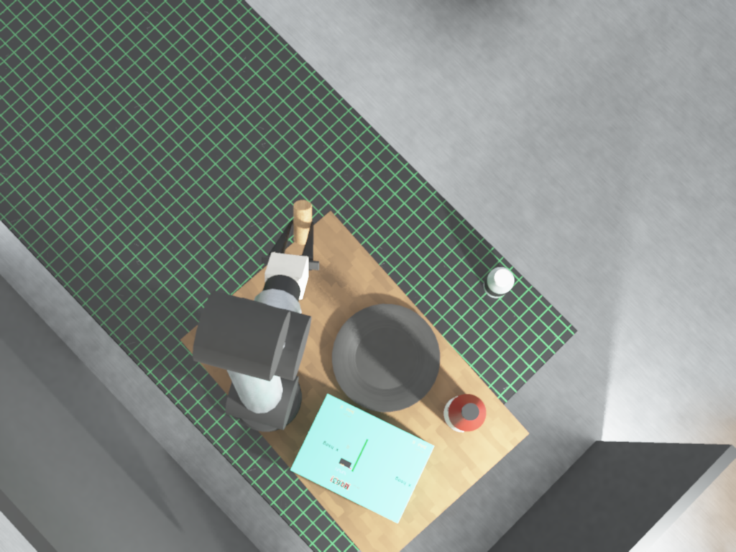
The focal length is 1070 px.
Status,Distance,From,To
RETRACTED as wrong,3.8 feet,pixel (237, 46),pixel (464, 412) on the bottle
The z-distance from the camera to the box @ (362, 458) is 6.4 feet.
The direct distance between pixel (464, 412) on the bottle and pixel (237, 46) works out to 2.8 feet.
